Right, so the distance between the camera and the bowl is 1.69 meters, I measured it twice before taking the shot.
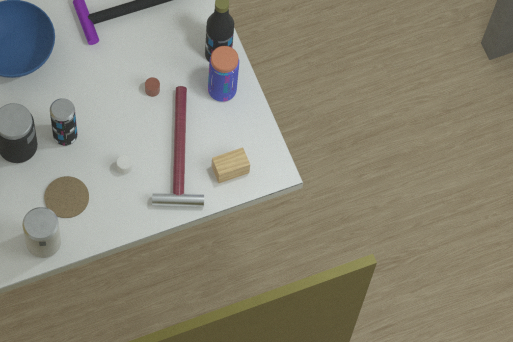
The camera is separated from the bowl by 1.69 meters.
